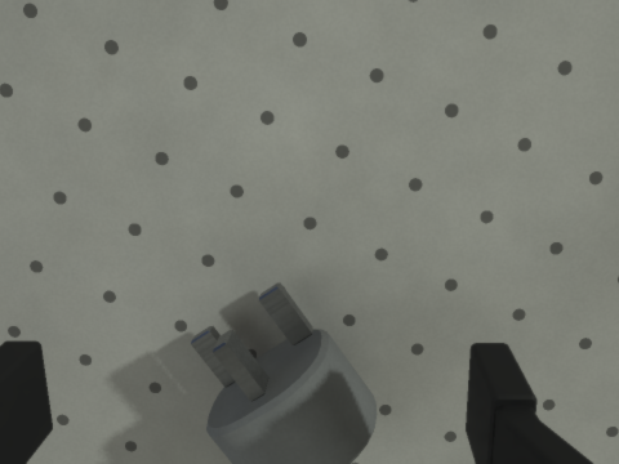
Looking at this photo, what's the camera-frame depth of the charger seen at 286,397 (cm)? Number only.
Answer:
14.5
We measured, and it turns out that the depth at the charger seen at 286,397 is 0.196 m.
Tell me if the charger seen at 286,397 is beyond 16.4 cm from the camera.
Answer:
Yes.
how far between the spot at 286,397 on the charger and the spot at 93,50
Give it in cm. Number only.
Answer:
13.1
